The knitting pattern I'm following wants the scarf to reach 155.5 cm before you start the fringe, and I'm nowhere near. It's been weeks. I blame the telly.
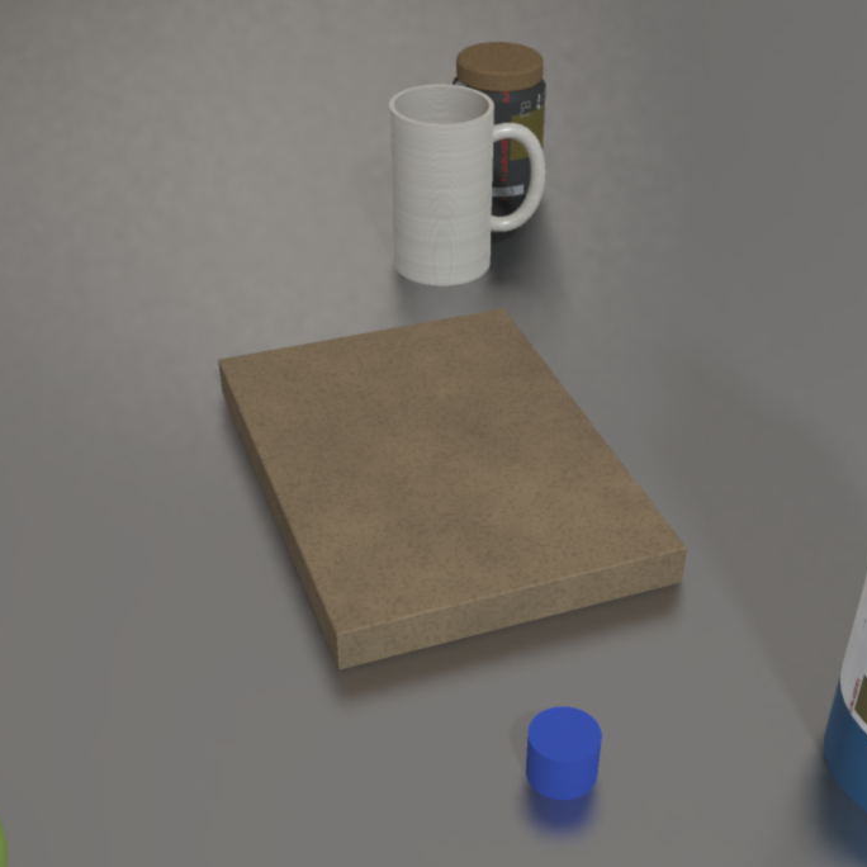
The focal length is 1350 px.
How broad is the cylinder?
3 cm
